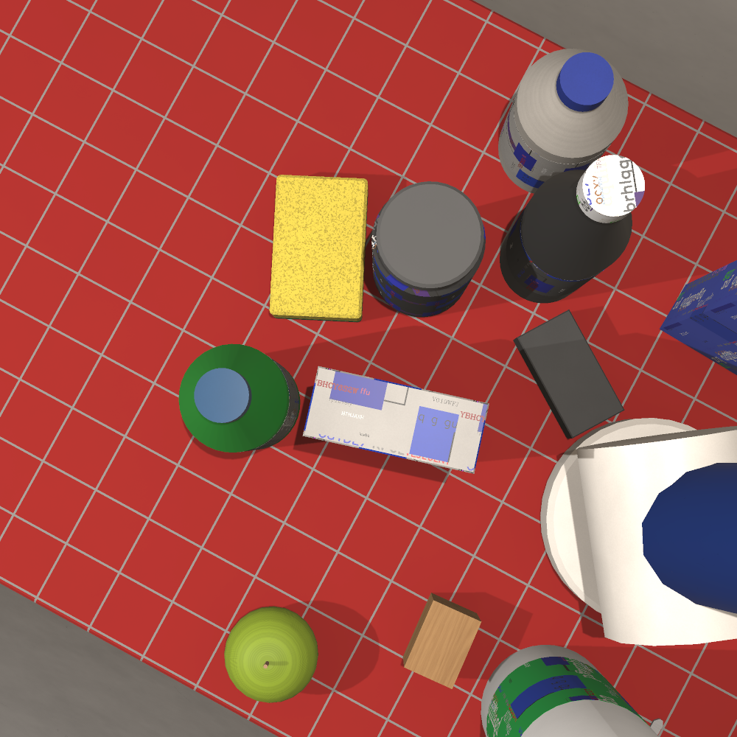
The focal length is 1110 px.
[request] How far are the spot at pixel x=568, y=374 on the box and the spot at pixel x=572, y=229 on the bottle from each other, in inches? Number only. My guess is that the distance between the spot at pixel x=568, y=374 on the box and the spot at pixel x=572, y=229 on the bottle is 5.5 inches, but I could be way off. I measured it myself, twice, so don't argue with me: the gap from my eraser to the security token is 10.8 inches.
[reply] 6.7
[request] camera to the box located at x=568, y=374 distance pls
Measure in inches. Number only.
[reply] 29
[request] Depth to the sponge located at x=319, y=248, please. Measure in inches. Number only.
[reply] 29.1
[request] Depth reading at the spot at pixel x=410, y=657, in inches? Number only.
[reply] 28.3
